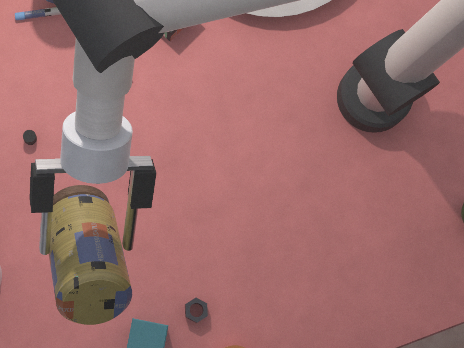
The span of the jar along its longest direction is 14.7 cm.
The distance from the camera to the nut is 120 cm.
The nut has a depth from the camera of 120 cm.
